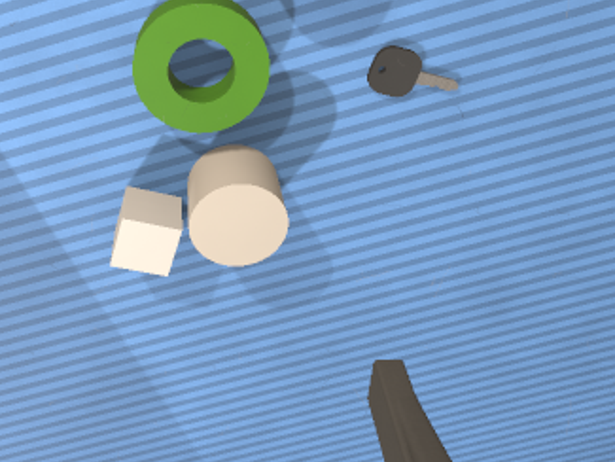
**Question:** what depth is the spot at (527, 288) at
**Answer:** approximately 43.4 cm

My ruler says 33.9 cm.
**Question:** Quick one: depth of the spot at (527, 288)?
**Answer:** 33.9 cm

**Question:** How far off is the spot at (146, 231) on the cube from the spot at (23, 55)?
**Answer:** approximately 8.3 cm

